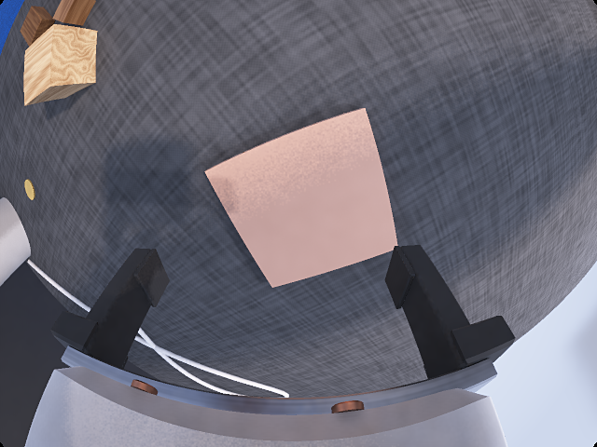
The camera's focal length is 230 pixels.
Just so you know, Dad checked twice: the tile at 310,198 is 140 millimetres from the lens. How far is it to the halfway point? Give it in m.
0.07 metres.
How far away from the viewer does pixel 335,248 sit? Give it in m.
0.158 metres.
